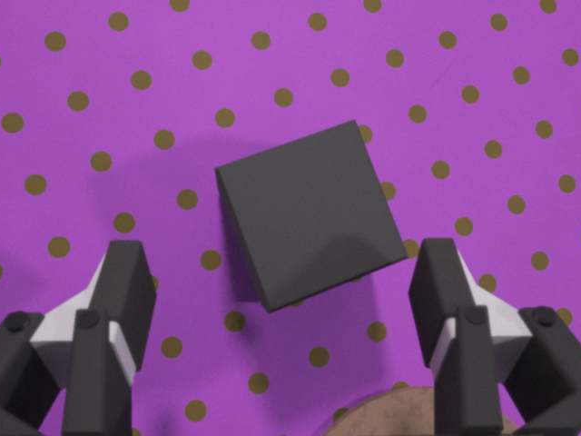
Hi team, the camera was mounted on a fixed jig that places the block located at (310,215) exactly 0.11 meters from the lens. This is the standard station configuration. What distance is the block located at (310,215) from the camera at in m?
0.11

